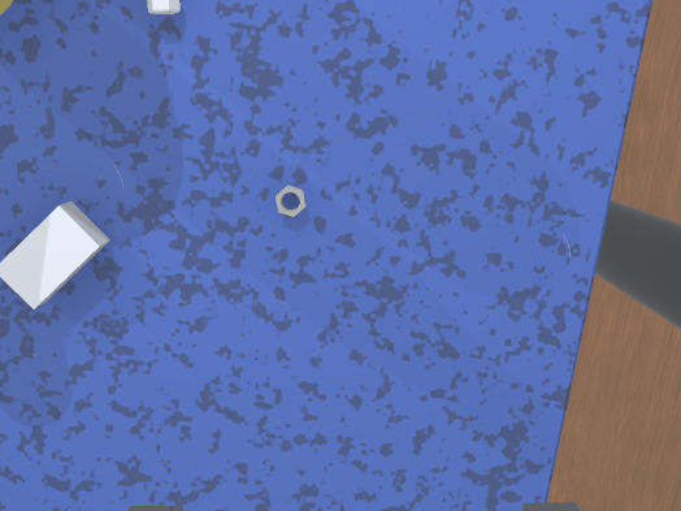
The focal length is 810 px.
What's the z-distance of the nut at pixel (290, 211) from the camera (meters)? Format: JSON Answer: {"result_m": 0.38}
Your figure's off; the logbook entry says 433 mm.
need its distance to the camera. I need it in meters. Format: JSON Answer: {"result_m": 0.433}
